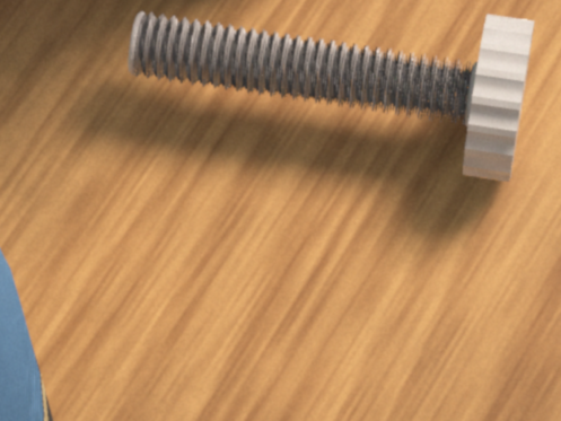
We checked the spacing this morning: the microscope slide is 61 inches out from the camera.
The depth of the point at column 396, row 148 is 18 inches.
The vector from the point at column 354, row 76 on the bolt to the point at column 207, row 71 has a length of 1 inch.
